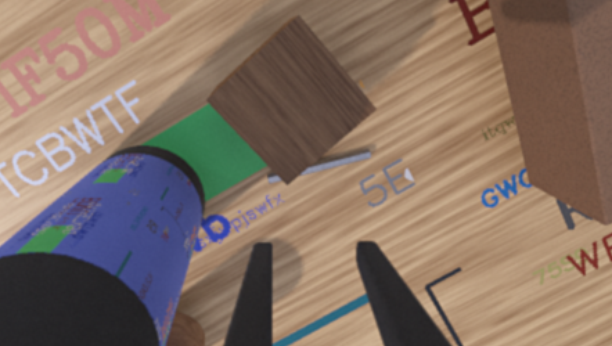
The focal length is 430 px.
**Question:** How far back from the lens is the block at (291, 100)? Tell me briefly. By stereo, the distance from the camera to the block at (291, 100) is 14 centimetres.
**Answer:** The camera is 14 centimetres from the block at (291, 100).

